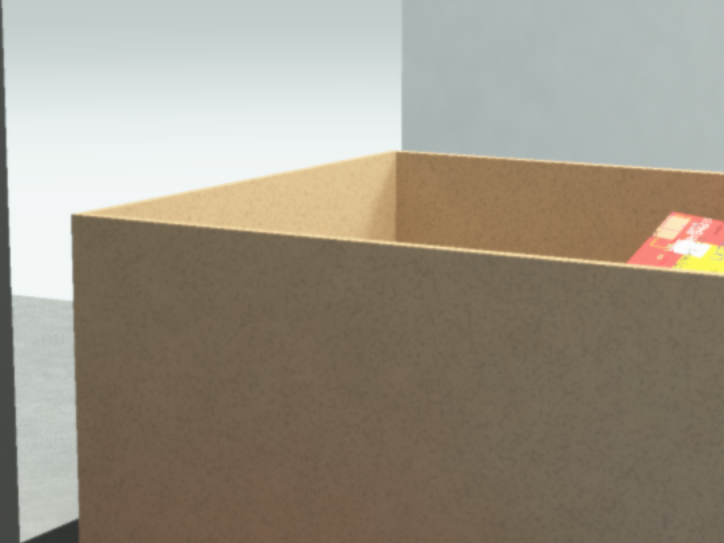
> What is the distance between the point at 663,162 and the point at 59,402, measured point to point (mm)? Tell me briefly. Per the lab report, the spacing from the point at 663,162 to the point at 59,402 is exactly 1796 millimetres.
1796 millimetres
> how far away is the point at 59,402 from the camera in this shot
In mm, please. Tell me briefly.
5892 millimetres.
